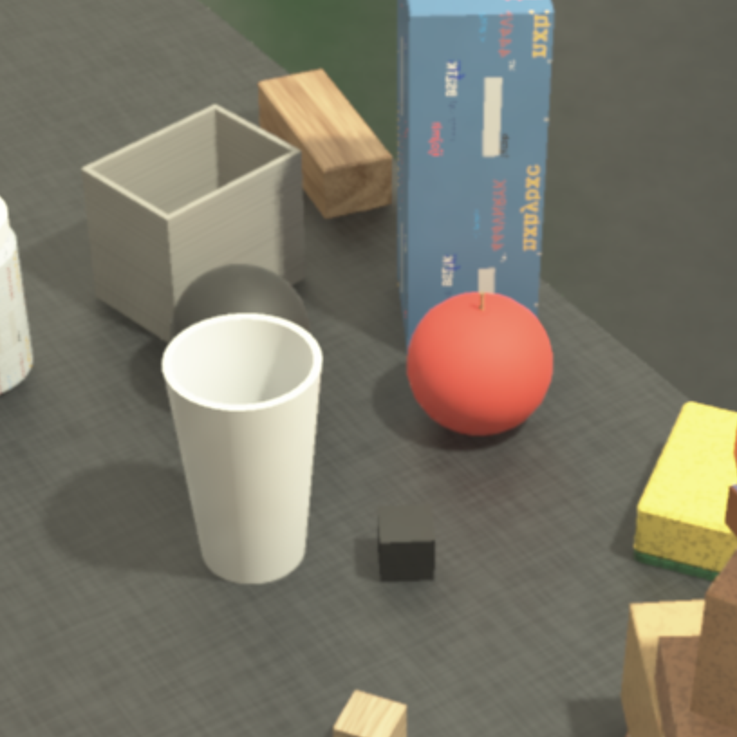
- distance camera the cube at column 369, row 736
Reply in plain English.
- Its depth is about 85.3 centimetres.
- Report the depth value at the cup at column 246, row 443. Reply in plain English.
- It's 88.8 centimetres away.
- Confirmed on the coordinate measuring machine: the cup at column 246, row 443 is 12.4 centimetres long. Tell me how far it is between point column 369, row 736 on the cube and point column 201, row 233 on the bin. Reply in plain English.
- Straight line: 32.7 centimetres.
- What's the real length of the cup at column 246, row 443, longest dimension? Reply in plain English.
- 12.4 centimetres.
